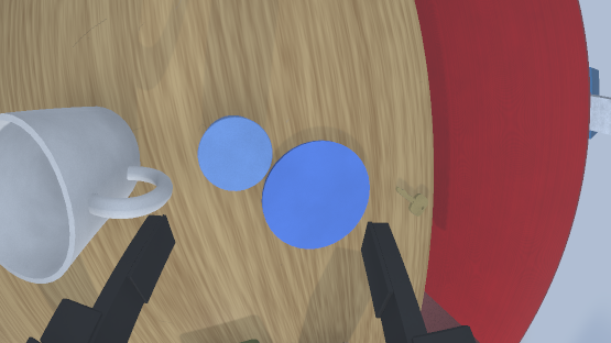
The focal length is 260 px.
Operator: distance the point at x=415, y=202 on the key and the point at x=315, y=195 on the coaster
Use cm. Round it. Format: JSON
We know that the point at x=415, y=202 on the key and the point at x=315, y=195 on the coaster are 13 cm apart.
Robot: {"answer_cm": 13}
